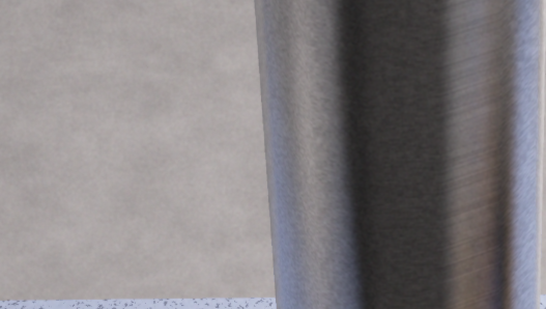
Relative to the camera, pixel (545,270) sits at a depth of 84.9 inches.
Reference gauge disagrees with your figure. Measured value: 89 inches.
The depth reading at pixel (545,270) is 89 inches.
